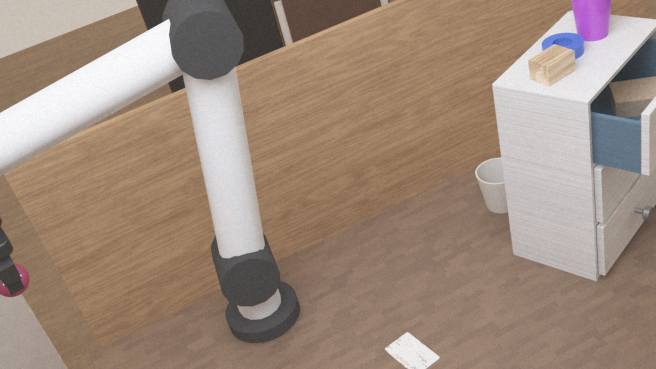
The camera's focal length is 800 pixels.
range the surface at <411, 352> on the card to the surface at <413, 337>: 0.03 m
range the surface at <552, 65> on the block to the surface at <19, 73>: 4.5 m
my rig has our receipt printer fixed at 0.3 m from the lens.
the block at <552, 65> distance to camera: 1.24 m
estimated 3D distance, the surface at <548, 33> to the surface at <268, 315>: 0.71 m
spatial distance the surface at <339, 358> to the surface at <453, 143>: 0.84 m
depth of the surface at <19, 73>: 5.07 m
